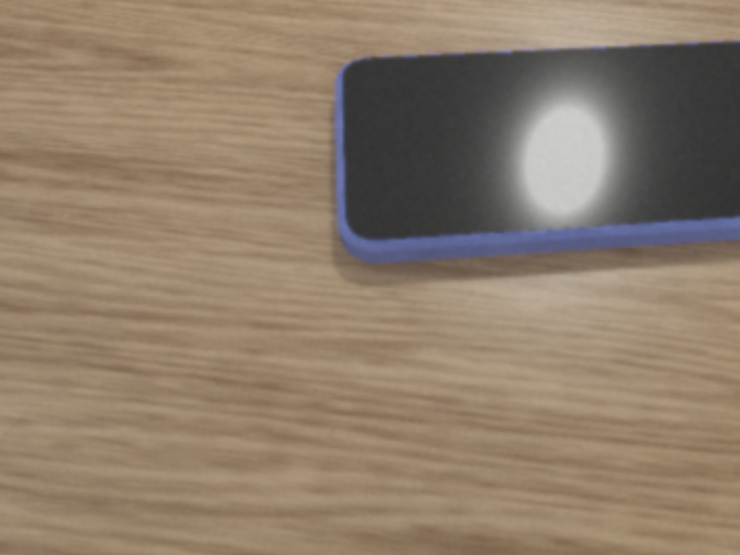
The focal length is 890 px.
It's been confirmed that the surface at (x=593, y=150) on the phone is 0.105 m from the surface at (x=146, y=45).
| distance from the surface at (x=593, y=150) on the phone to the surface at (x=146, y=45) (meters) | 0.105 |
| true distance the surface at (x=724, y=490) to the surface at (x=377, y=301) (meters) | 0.07 |
